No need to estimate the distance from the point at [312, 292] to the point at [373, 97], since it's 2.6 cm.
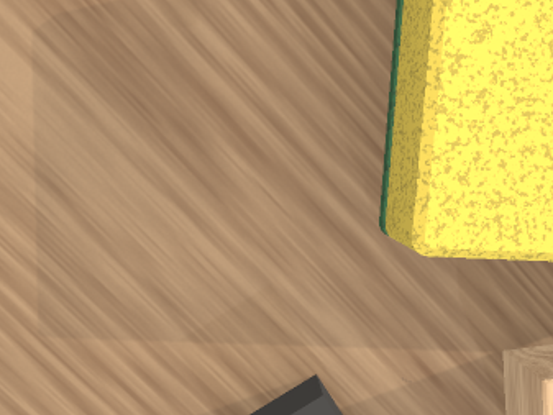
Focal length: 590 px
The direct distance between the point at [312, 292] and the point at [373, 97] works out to 2.6 cm.
